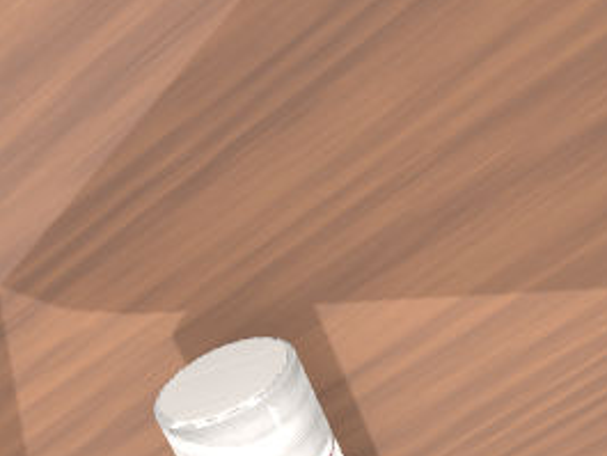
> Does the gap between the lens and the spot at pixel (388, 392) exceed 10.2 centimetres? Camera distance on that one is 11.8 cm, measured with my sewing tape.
yep
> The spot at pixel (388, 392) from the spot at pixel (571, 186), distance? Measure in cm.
3.4 centimetres
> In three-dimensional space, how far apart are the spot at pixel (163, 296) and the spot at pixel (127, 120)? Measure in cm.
2.1 centimetres
